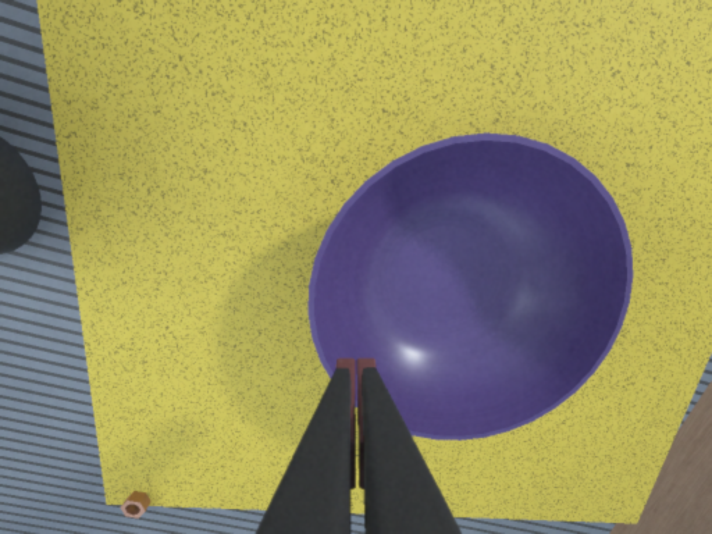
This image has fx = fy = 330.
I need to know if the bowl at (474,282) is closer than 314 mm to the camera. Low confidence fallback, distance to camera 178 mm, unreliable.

Yes

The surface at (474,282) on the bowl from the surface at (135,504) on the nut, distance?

300 mm

